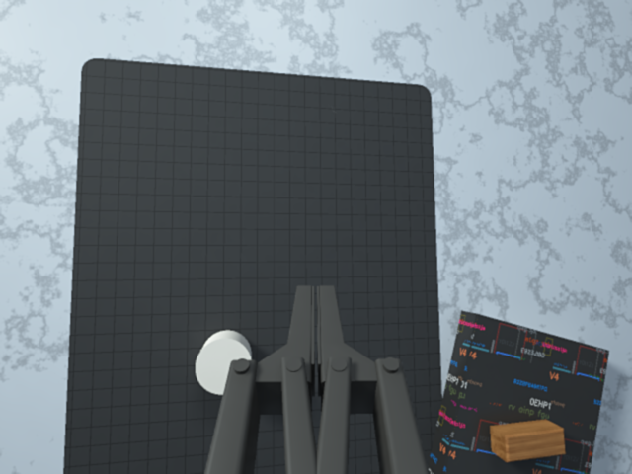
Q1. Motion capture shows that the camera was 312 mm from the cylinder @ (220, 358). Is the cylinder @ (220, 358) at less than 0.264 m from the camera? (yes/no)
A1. No

